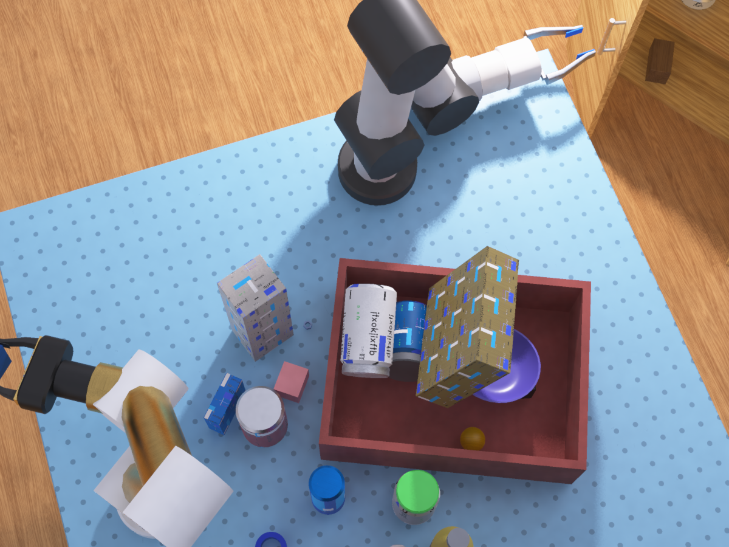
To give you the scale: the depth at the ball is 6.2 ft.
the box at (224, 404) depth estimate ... 6.1 ft
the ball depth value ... 6.2 ft
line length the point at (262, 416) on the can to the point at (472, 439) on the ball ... 1.2 ft
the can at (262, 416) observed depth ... 6 ft
